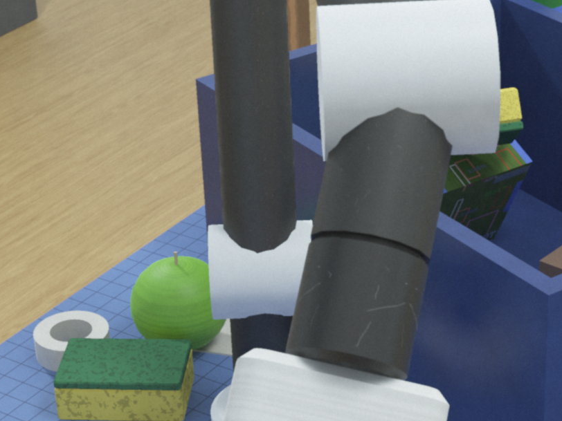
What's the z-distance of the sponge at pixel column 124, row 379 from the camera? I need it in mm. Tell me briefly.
Roughly 1157mm.
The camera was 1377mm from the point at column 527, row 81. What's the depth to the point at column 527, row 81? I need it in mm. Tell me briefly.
It's 1377mm, as stated.
